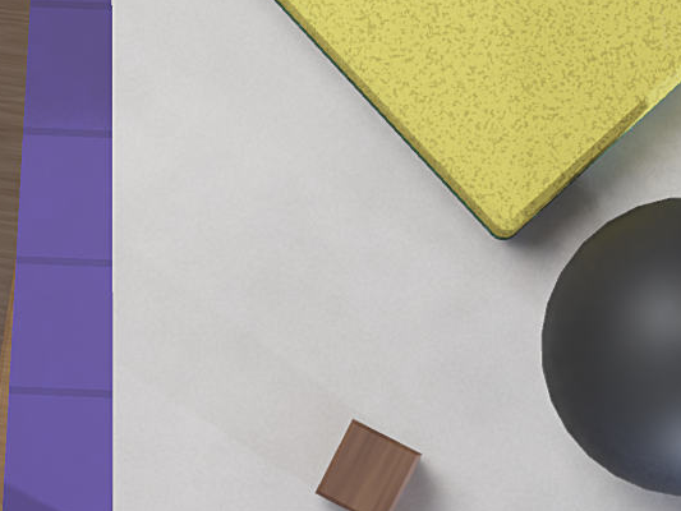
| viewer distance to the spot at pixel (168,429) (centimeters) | 61.7 |
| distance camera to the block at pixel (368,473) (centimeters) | 58.9 |
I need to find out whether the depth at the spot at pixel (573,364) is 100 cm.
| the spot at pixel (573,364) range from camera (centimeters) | 56.6 |
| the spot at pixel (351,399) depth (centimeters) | 61.7 |
